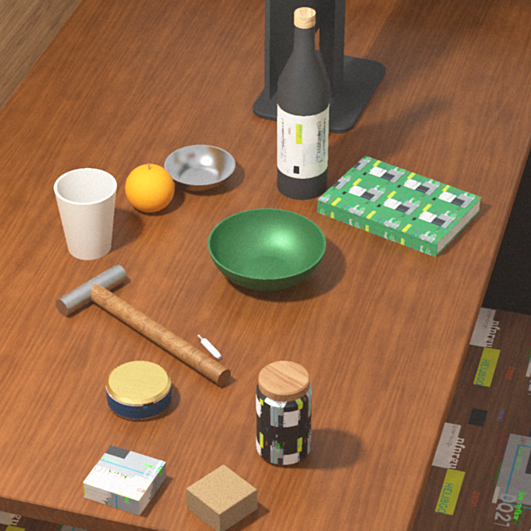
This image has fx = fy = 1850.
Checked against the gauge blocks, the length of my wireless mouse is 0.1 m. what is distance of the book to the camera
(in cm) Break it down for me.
Physical size ≈ 20.6 cm
Opposite edges: (337, 181), (463, 228)
Apparent size = sqrt((463 - 337)^2 + (228 - 181)^2) = 134 px
Distance from the camera = focal length * physical size / apparent size = 1850 * 20.6 / 134 = 284.4 cm
